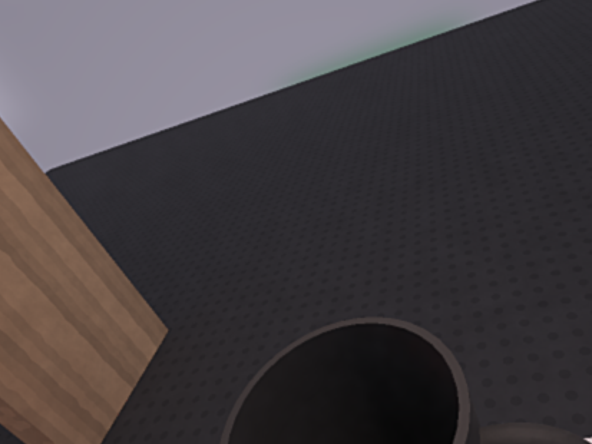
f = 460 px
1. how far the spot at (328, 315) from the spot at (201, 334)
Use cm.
approx. 48.9 cm
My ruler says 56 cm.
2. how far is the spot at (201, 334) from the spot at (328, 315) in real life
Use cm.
56 cm
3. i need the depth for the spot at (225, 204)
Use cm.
approx. 295.8 cm
